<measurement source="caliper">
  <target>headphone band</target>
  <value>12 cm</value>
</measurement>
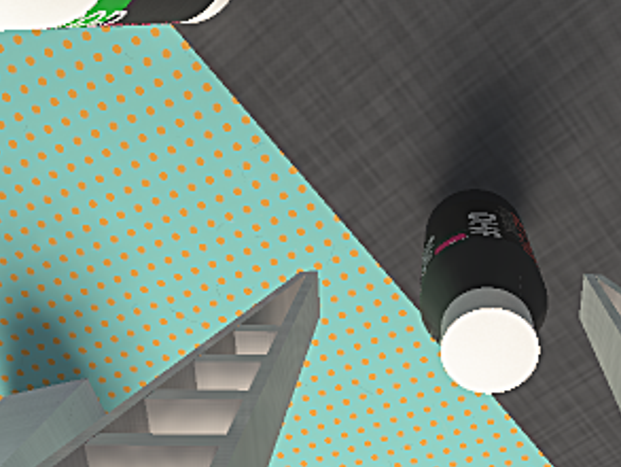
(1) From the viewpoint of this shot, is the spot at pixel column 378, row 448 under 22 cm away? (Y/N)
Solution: N
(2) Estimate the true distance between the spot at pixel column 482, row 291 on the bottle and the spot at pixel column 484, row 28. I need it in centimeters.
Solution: ~11 cm
